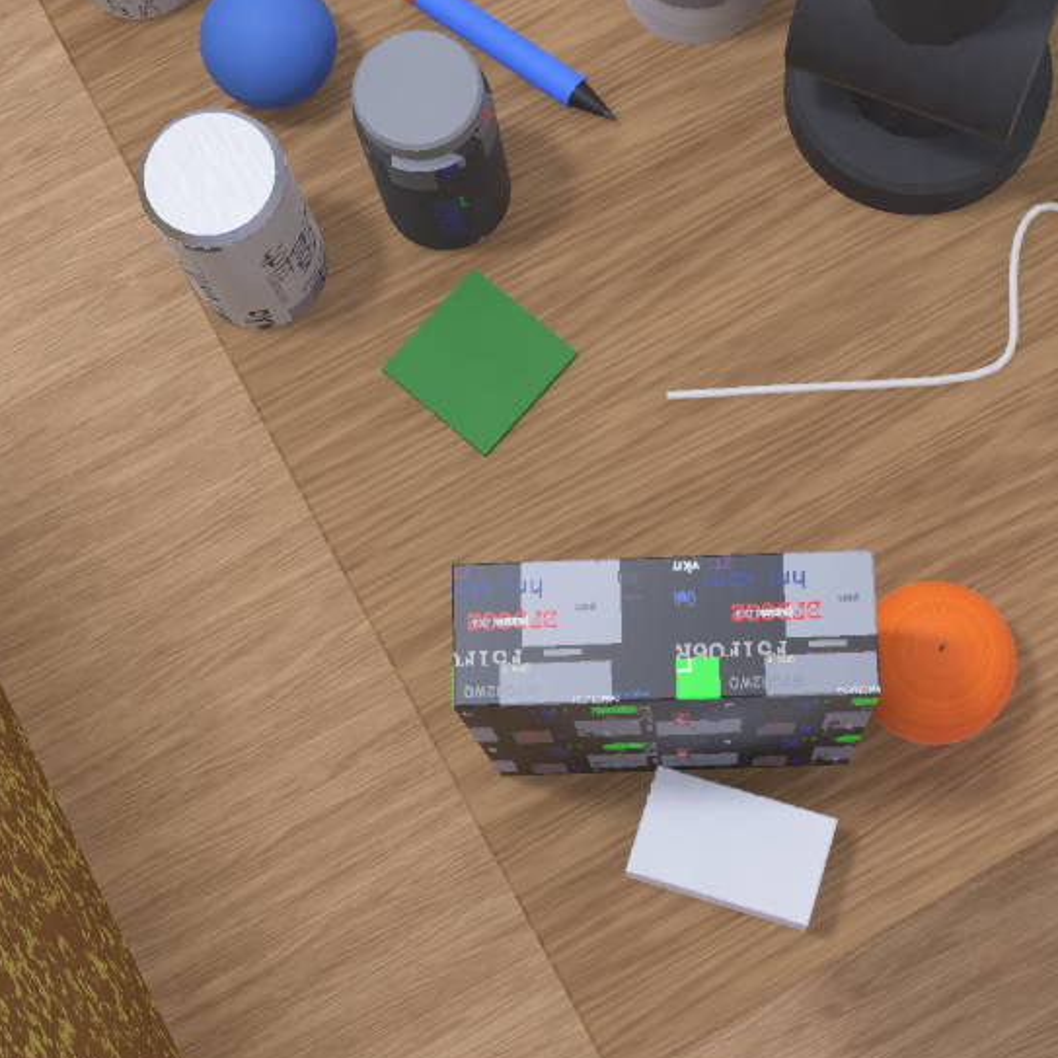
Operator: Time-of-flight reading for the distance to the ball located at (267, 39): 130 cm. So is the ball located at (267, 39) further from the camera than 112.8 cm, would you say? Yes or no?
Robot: Yes.
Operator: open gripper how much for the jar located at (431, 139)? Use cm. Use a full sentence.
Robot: The true width of the jar located at (431, 139) is 7.3 cm.
